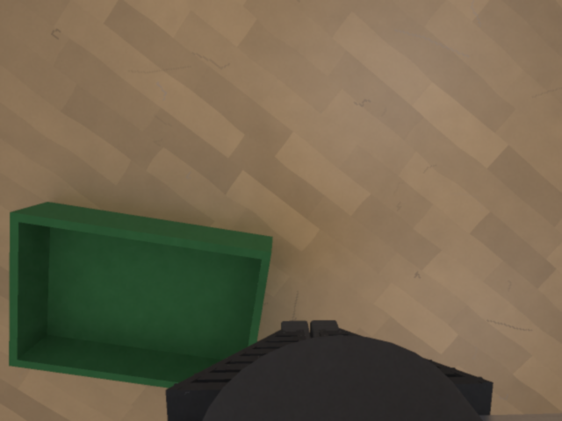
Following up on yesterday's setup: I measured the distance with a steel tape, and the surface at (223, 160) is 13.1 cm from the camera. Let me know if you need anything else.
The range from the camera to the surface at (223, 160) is 13.1 cm.
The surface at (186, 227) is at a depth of 13 cm.
